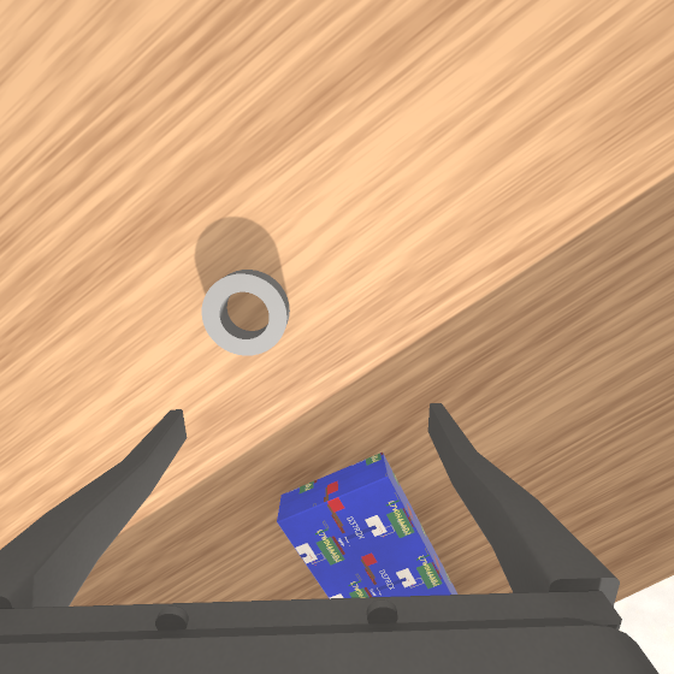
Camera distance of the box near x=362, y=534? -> About 291 millimetres
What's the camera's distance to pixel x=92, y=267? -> About 255 millimetres
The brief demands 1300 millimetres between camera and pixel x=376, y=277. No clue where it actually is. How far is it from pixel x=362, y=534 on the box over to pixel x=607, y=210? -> About 285 millimetres
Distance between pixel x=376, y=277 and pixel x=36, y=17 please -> About 242 millimetres
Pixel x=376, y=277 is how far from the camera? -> About 260 millimetres
